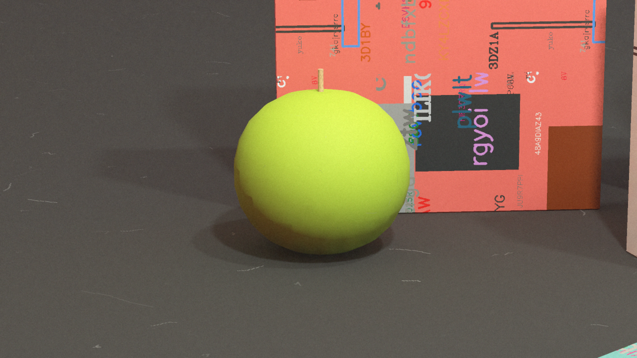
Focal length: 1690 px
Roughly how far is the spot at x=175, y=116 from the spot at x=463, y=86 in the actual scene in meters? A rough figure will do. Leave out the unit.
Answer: 0.29
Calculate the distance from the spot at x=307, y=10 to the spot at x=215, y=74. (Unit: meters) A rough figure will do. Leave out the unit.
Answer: 0.4
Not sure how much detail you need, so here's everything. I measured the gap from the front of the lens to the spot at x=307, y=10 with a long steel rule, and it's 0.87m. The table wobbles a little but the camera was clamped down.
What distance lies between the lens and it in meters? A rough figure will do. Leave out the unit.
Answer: 0.87
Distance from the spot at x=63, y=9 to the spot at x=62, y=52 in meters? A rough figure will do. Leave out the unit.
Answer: 0.25
